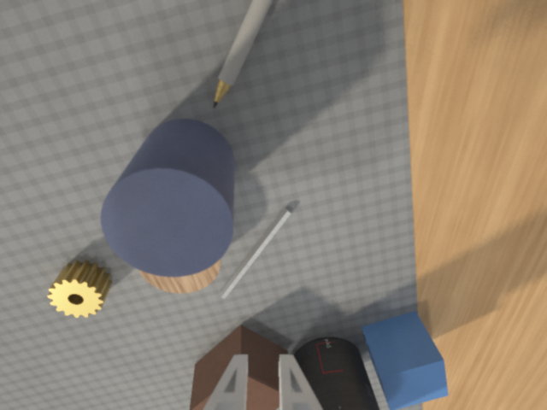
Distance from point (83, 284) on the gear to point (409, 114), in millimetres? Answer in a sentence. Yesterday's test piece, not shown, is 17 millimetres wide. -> Measured in 3D, the distance from point (83, 284) on the gear to point (409, 114) is 194 millimetres.
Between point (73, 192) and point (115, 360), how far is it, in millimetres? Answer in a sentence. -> The straight-line distance between point (115, 360) and point (73, 192) is 133 millimetres.
